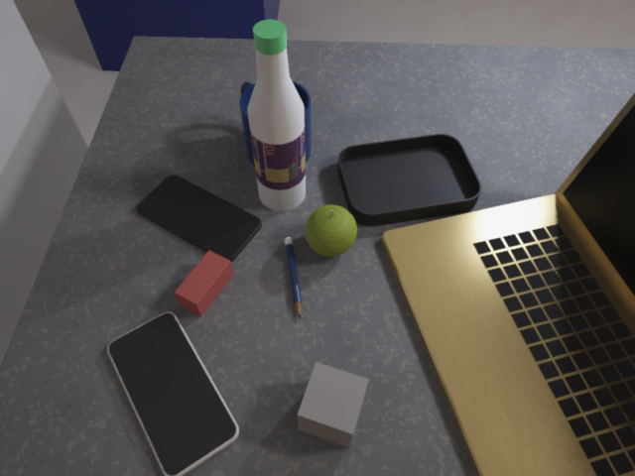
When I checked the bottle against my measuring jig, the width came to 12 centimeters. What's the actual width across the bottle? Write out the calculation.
Real span: about 12.0 cm (given)
There's nothing to calculate: the width is 12.0 cm.
